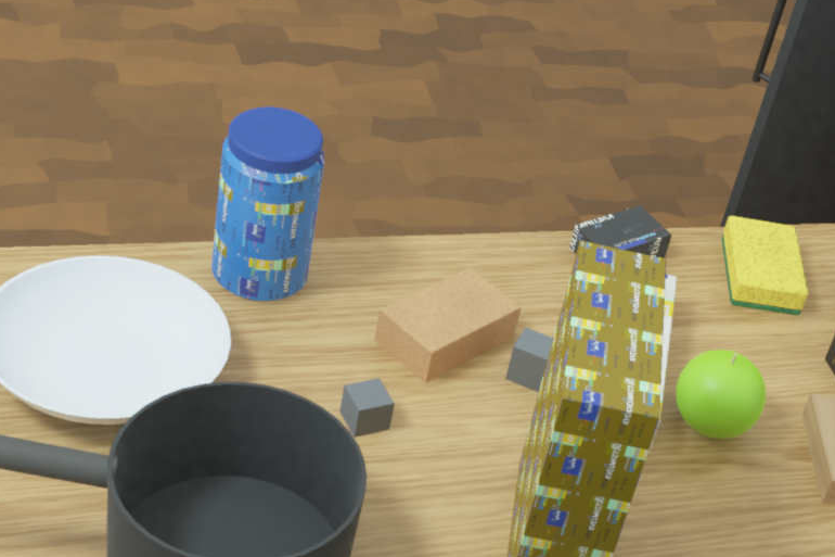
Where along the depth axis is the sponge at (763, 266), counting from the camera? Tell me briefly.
I'd say 156 centimetres.
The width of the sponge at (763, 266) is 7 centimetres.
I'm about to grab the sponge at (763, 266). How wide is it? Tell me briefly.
7 centimetres wide.
